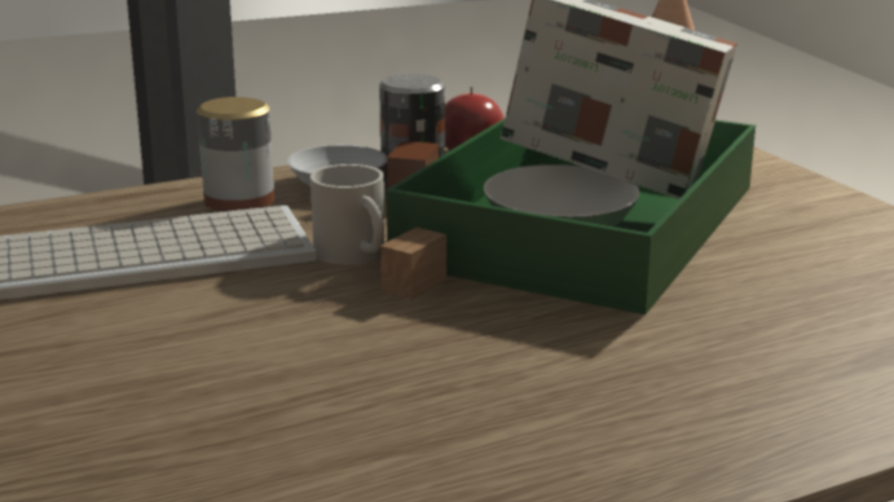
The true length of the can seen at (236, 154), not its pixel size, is 11.9 cm.
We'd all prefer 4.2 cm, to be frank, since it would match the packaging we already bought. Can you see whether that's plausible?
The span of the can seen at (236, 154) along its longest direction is 11.9 cm.
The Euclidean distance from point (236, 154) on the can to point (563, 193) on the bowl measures 34.4 cm.
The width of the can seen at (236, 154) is 7.1 cm.
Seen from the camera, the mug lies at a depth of 118 cm.
